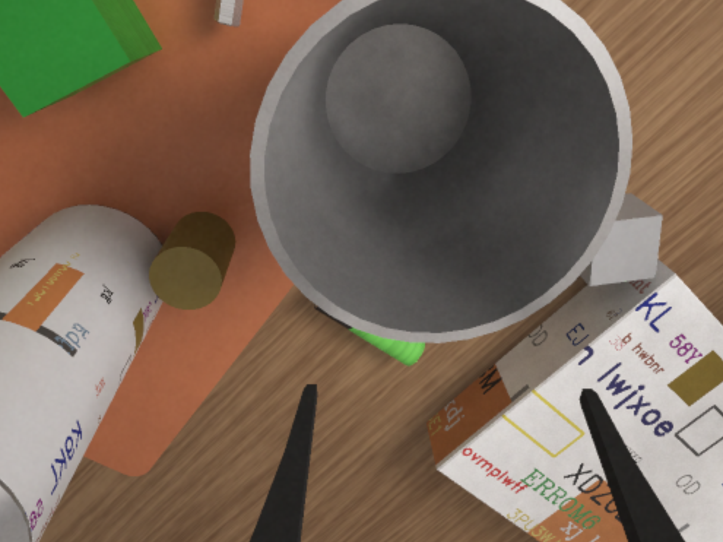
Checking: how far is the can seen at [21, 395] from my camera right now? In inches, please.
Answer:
Depth: 5.5 inches.
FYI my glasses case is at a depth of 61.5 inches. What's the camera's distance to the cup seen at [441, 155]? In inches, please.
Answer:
It's about 8.9 inches away.
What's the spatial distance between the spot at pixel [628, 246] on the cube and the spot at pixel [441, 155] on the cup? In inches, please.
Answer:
Roughly 3.1 inches.
